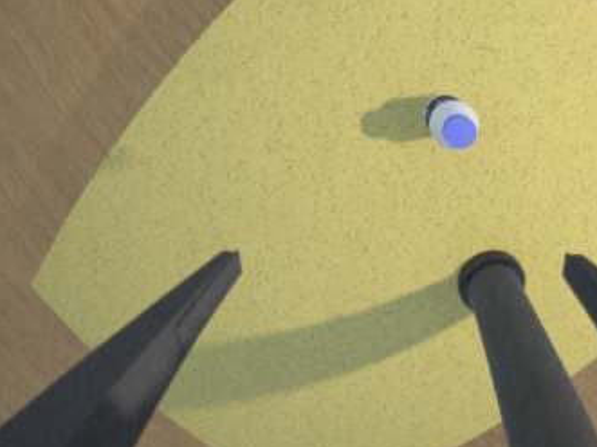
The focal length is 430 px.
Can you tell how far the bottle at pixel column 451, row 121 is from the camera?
344 mm
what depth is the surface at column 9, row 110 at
1653 mm
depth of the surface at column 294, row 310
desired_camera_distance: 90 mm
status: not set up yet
596 mm
